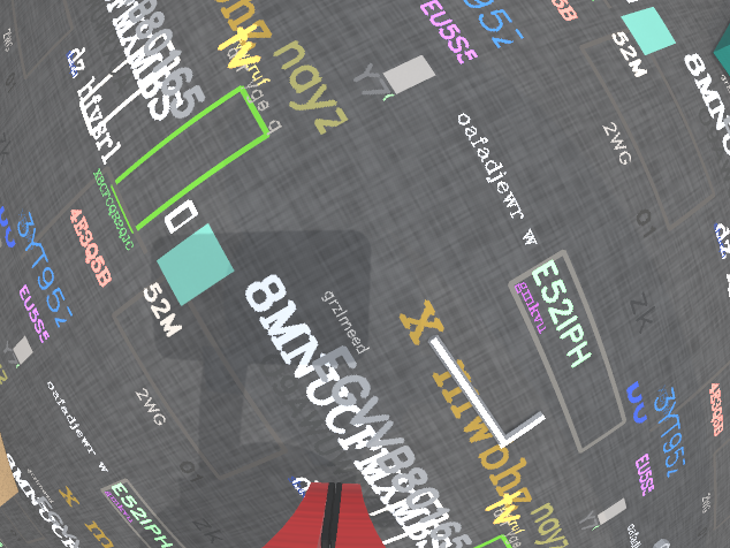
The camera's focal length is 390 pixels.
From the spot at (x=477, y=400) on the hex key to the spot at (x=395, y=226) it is 0.067m.
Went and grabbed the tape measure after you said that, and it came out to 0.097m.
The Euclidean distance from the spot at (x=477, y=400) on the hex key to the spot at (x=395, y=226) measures 0.097m.
